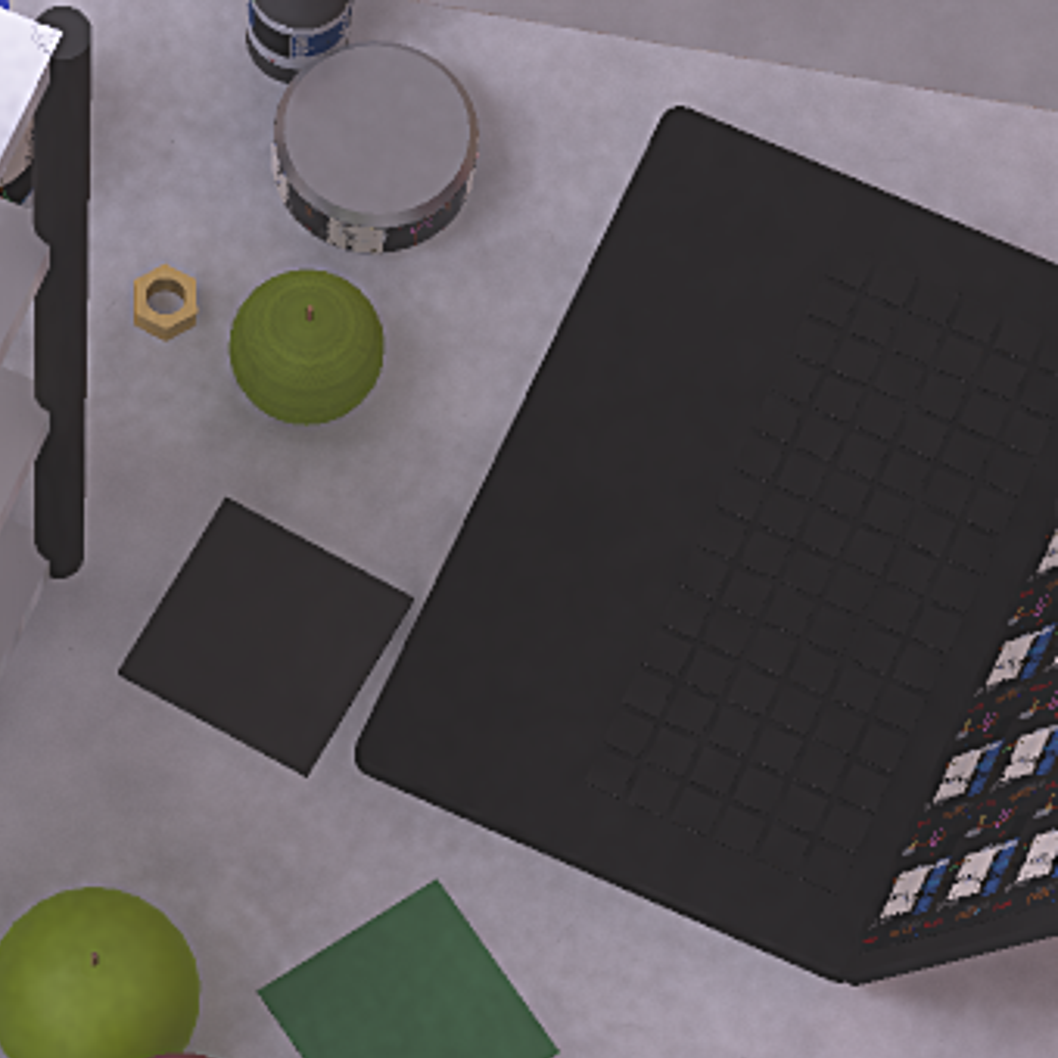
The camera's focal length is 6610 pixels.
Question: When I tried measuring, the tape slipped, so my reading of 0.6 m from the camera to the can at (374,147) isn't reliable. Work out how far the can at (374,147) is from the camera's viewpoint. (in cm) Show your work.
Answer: Actual size ≈ 8.2 cm
Endpoints: (276, 133), (473, 161)
Size in the image = √((473 − 276)² + (161 − 133)²) = 199 px
Distance = focal length × actual size ÷ size in the image = 6610 × 8.2 ÷ 199 = 272.4 cm
